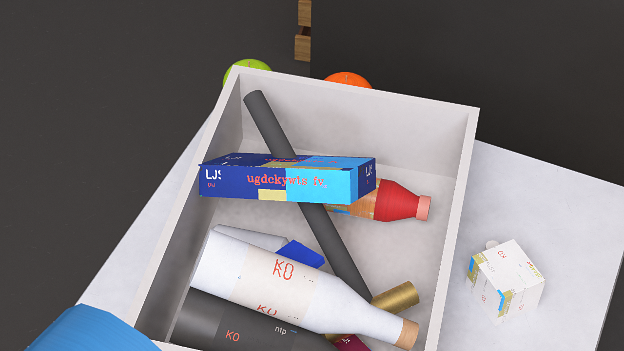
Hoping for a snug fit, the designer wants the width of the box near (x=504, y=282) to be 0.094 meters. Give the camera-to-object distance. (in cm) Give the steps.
Real span ≈ 7.5 cm
Opposite edges: (477, 300), (531, 262)
Apparent span = √((531 - 477)² + (300 - 262)²) = 66 px
Focal length ≈ 1000 px
Distance from the camera = focal length · real span / apparent span = 1000 · 7.5 / 66 = 113.6 cm
